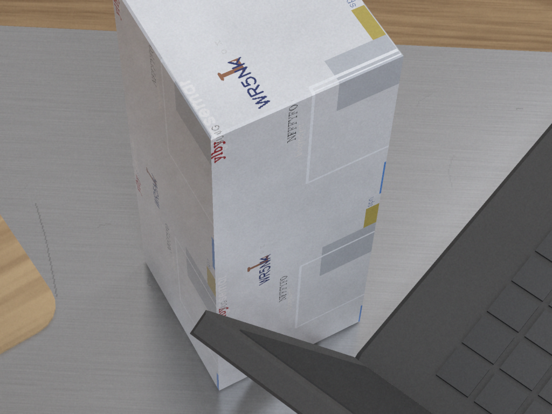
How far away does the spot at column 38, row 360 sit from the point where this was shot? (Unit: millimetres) The depth is 574 millimetres.
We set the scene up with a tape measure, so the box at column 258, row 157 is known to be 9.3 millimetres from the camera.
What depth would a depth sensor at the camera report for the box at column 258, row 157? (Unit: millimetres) It looks closer to 432 millimetres, so I'd double-check that 9.3 millimetres.
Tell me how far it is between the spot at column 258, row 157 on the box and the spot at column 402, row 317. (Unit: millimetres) Somewhere around 167 millimetres.
